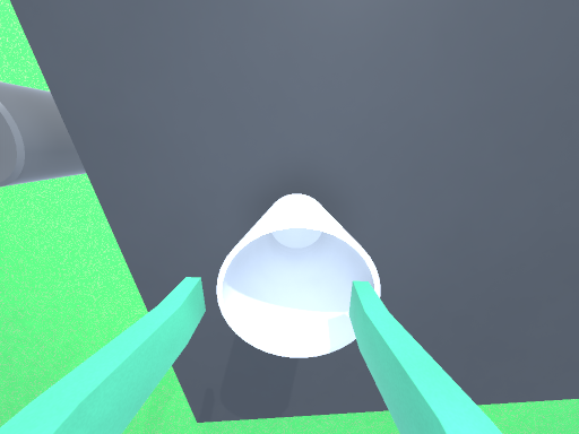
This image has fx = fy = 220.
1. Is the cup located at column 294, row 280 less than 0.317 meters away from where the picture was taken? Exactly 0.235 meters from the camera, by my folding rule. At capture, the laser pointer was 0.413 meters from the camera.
yes
